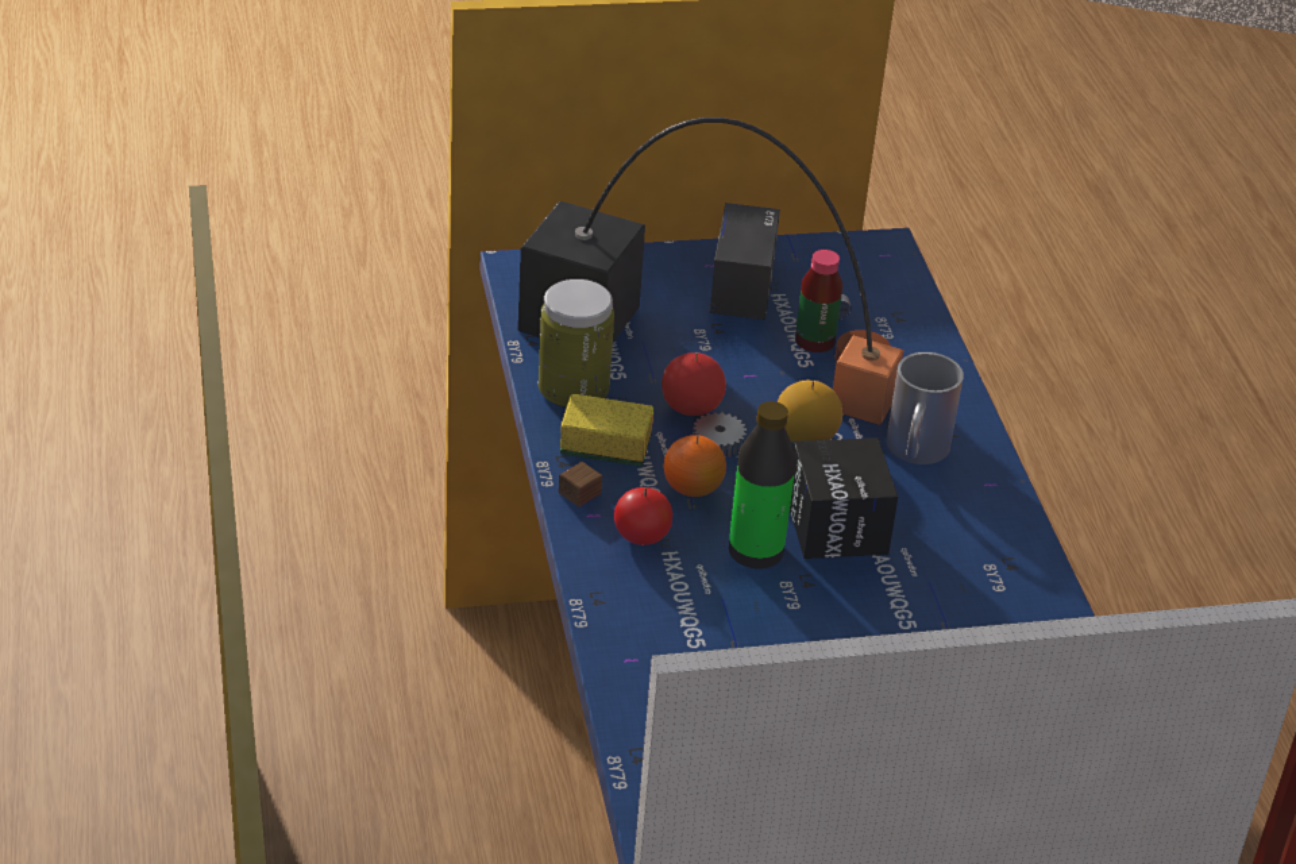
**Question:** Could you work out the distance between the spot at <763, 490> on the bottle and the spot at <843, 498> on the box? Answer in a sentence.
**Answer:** From the spot at <763, 490> on the bottle to the spot at <843, 498> on the box it is 0.09 m.

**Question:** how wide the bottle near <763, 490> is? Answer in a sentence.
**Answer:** The width across the bottle near <763, 490> works out to 0.06 m.

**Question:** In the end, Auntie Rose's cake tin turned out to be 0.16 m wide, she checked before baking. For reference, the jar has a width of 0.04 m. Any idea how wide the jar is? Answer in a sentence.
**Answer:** In reality, the jar is 0.04 m wide.

